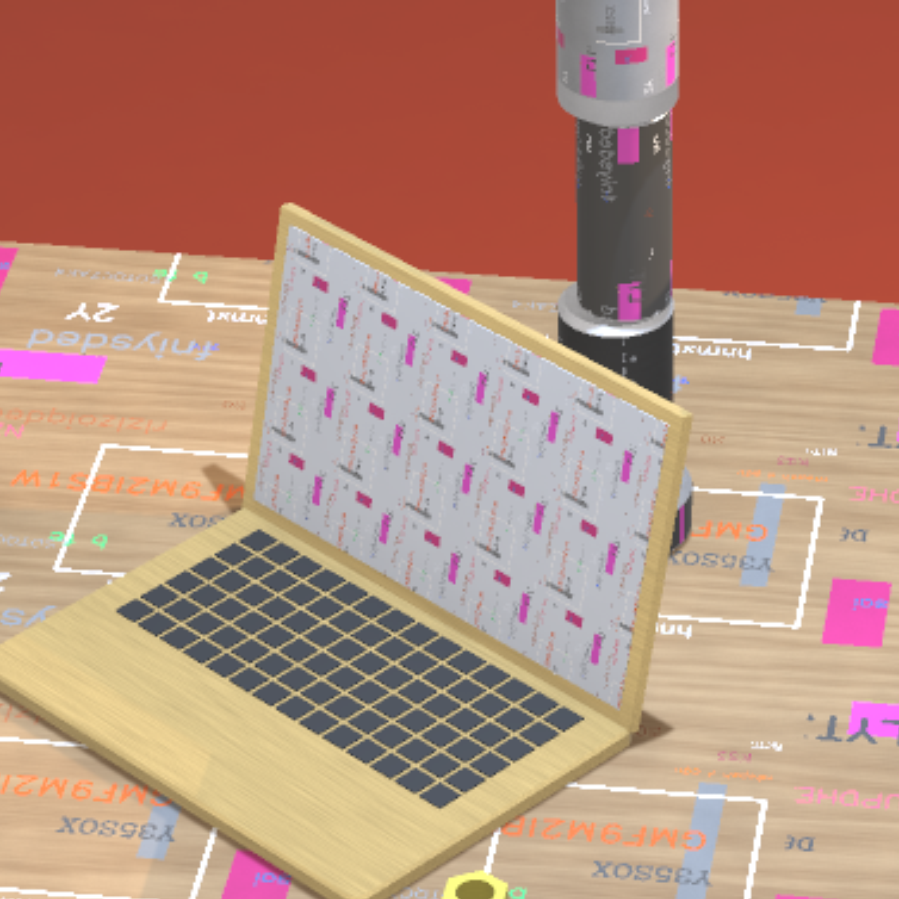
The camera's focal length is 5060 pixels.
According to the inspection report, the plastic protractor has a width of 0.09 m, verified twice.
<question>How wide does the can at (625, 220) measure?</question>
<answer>0.05 m</answer>
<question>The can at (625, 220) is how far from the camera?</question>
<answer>2.79 m</answer>
